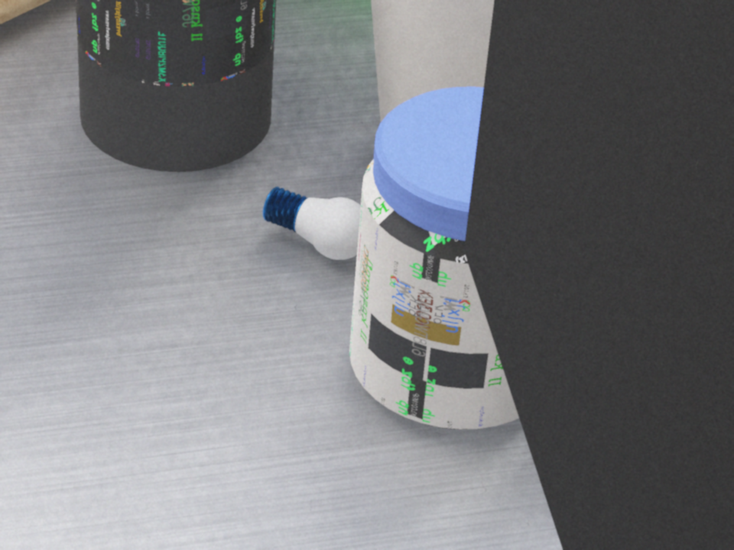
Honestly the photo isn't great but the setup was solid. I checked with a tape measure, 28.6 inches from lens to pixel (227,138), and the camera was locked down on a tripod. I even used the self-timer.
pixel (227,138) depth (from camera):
28.6 inches
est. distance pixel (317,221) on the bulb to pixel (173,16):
3.3 inches
